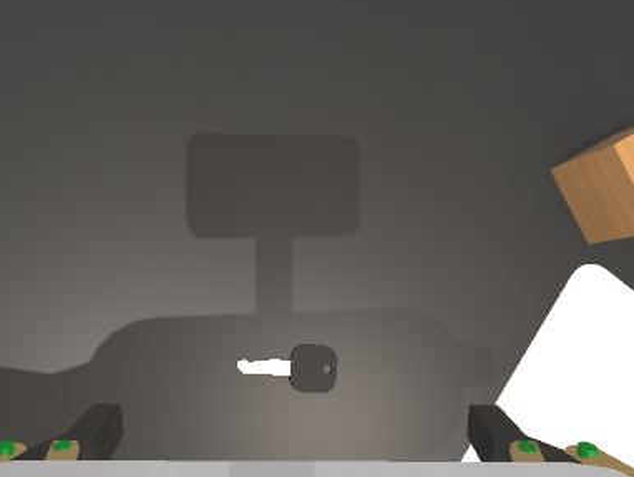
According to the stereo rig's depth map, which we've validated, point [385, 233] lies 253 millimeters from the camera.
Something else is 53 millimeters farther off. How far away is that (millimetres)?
306 millimeters.
